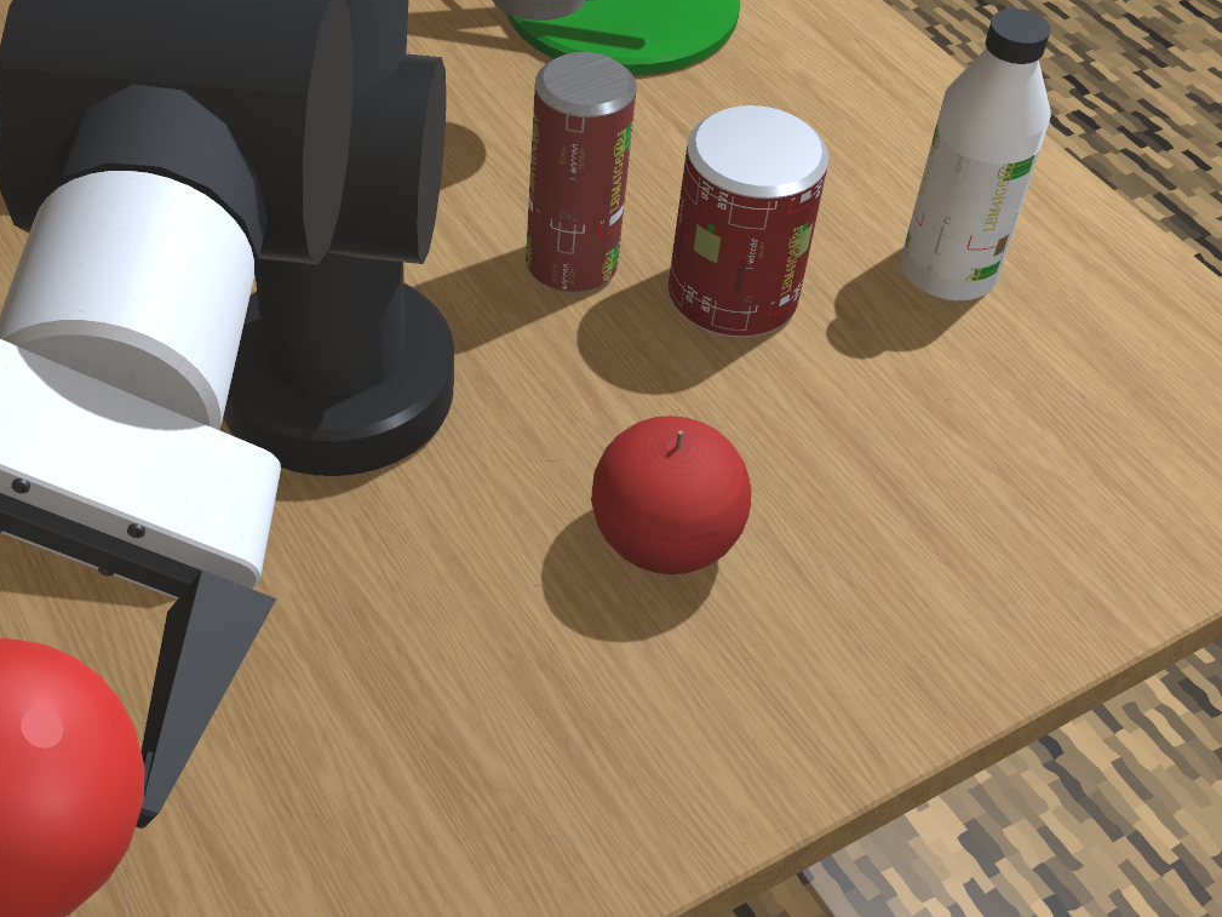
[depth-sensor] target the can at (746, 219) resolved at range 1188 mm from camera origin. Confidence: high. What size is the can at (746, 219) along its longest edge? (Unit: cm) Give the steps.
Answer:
Depth = 118.8 cm (from the question)
Opposite edges: (727, 334), (765, 107)
Apparent size = sqrt((765 - 727)^2 + (334 - 107)^2) = 230 px
Focal length ≈ 1740 px
Real size = depth * apparent size / focal length = 118.8 * 230 / 1740 = 15.7 cm
